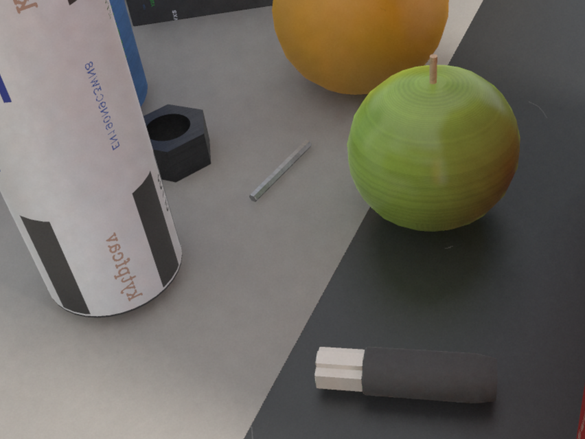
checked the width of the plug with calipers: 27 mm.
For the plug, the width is 27 mm.
